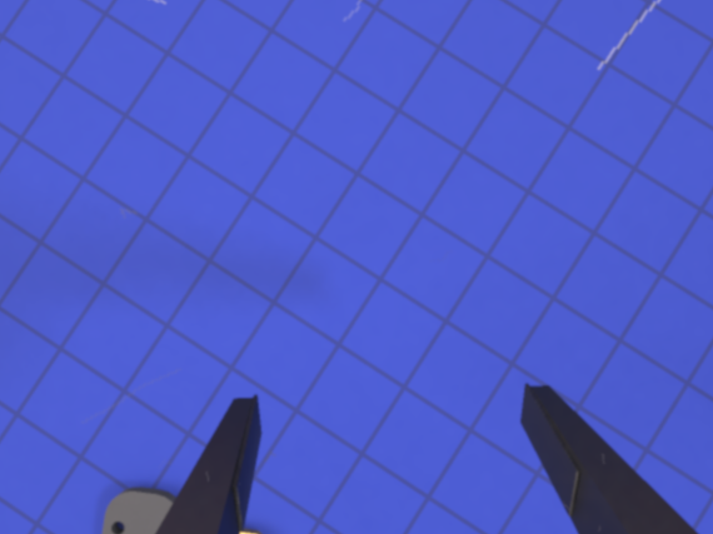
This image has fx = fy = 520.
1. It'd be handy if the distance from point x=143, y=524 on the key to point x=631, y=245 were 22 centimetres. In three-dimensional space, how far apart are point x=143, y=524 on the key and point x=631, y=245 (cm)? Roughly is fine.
17
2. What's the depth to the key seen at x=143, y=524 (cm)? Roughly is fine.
15
